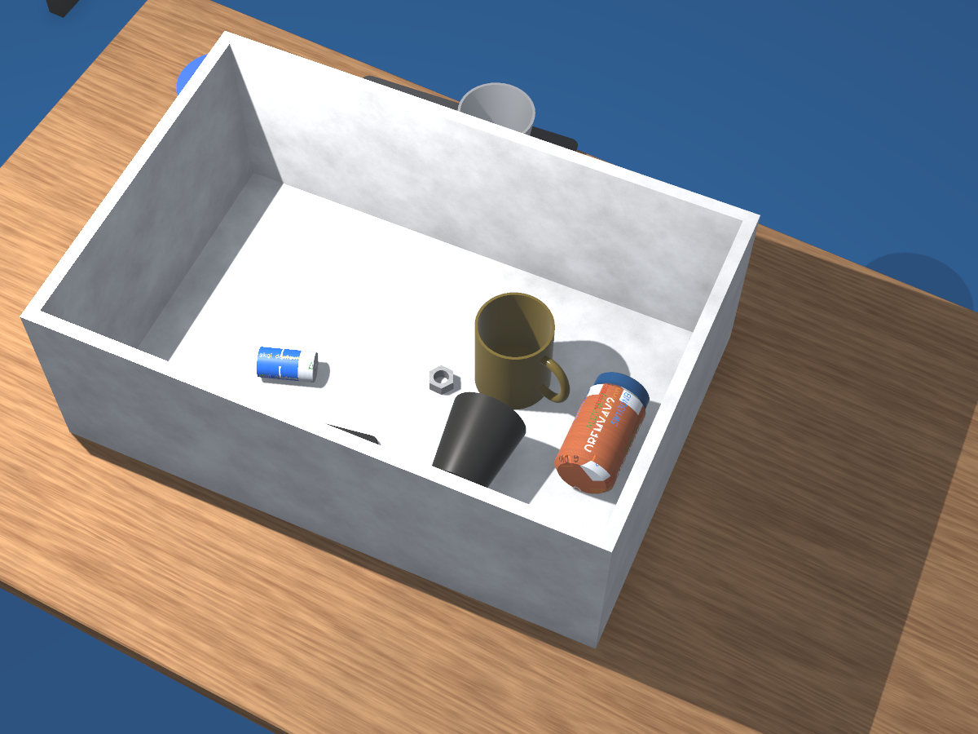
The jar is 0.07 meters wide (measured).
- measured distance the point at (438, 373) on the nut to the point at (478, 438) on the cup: 0.16 meters
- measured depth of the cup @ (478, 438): 1.79 meters
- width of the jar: 0.07 meters
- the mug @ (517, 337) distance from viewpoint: 1.94 meters
